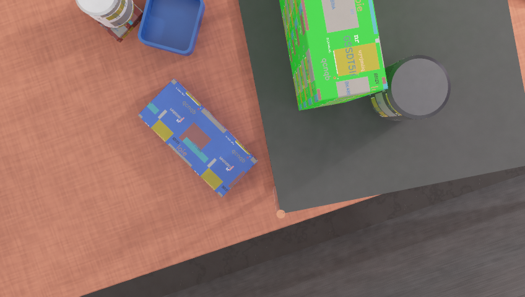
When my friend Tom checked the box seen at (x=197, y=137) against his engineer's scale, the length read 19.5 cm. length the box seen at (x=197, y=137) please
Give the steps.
Real span = 19.5 cm (from the question)
No estimate is needed, so the answer is 19.5 cm.
